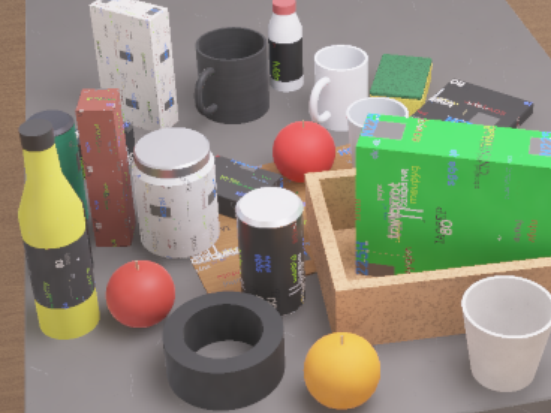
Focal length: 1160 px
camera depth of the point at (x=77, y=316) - 116.3 centimeters.
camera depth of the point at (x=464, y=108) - 147 centimeters.
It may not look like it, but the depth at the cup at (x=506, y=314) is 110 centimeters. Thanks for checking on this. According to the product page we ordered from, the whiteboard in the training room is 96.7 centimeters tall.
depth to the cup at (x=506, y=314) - 110 centimeters.
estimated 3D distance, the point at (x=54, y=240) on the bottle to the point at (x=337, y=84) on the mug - 46.2 centimeters.
